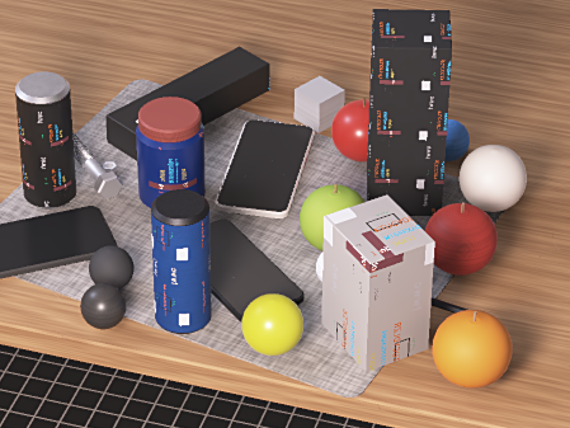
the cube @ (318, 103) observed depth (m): 2.31
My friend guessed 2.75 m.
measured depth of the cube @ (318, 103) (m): 2.31
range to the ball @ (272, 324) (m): 2
